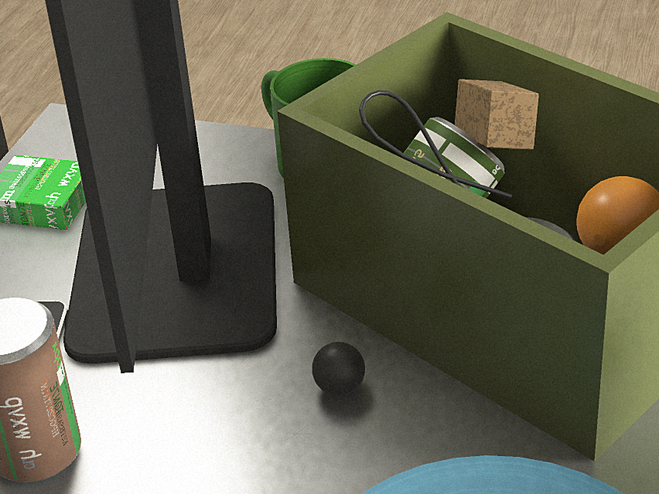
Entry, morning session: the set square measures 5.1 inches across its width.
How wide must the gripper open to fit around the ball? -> Approx. 1.5 inches.
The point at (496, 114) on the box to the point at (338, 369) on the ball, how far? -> Approx. 8.8 inches.
